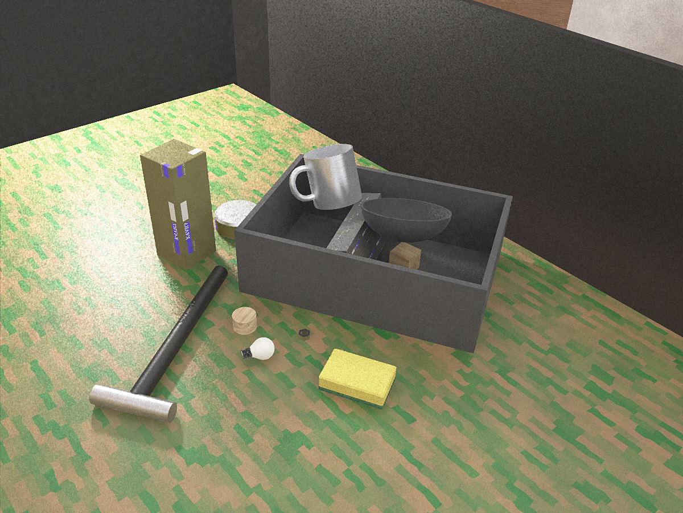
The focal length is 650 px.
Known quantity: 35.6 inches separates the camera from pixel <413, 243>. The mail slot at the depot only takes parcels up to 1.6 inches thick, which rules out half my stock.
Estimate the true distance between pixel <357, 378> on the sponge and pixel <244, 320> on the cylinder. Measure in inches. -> Straight-line distance, pixel <357, 378> on the sponge to pixel <244, 320> on the cylinder: 6.1 inches.
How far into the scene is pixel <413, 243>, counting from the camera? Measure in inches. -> Along the camera's viewing axis, pixel <413, 243> is 35.6 inches out.
